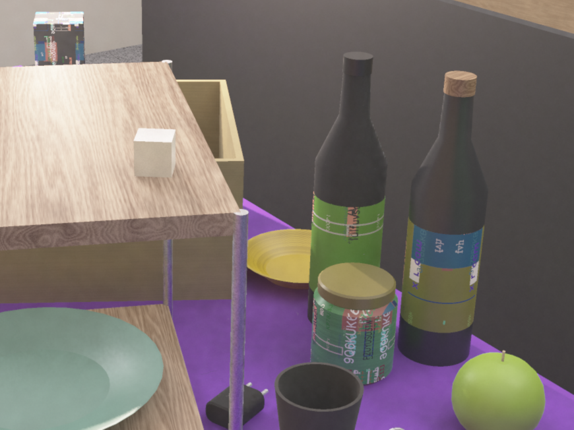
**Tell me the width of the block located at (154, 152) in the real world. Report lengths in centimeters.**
3

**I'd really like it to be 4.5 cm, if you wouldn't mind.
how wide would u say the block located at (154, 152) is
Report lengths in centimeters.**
3

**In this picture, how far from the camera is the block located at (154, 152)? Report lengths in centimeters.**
81

